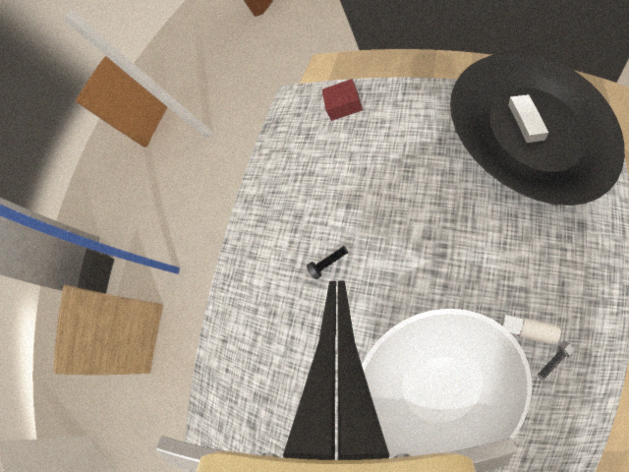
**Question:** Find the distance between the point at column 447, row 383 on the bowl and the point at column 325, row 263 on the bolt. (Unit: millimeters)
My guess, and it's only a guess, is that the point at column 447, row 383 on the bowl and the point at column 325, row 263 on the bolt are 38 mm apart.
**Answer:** 136 mm

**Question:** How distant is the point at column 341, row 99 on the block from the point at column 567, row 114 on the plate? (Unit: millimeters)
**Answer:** 233 mm

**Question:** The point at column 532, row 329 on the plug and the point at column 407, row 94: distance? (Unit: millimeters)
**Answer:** 247 mm

